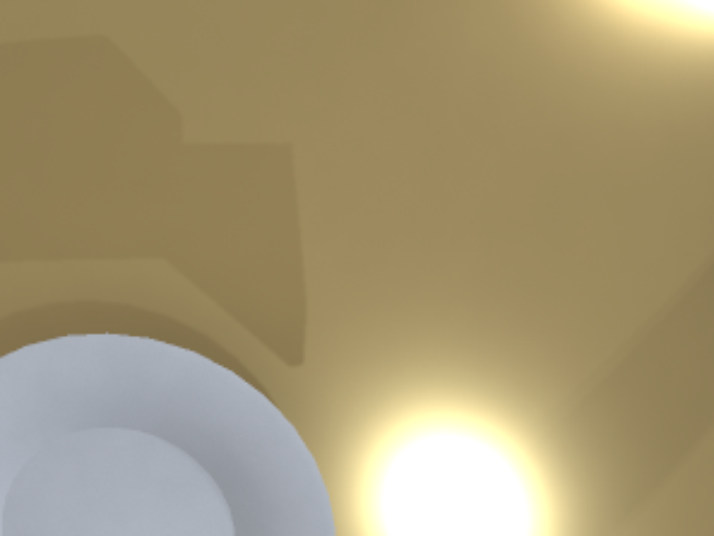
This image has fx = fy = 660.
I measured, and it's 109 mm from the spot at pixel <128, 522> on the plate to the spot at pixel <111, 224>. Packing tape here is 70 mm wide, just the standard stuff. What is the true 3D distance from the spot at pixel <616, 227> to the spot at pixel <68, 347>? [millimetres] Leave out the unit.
211

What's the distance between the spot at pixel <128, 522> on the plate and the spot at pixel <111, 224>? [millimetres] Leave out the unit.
109

